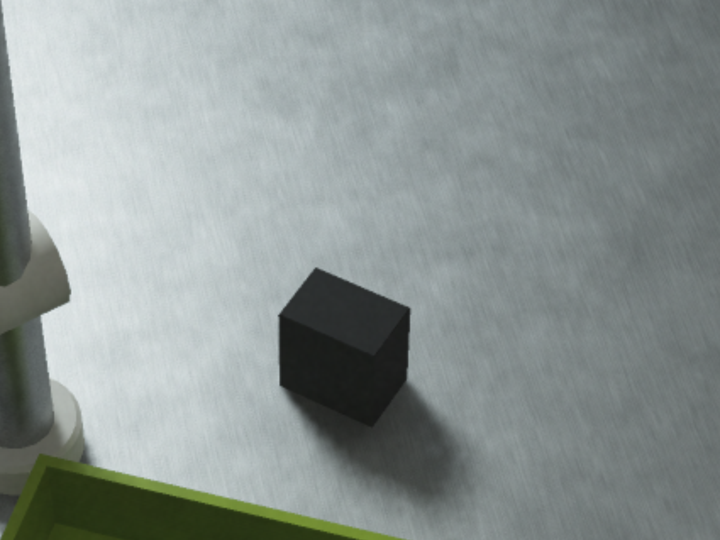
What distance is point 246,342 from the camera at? The camera is 1.89 m from point 246,342.
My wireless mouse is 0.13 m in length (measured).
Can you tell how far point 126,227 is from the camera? Roughly 1.98 m from the viewpoint.
